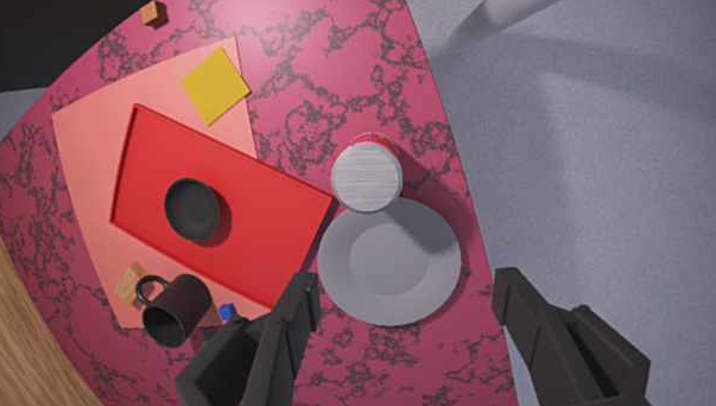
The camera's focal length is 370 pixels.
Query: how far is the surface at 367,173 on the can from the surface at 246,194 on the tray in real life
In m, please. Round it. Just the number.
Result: 0.21
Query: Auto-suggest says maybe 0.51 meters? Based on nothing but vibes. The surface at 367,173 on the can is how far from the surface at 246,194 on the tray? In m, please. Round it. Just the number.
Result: 0.21
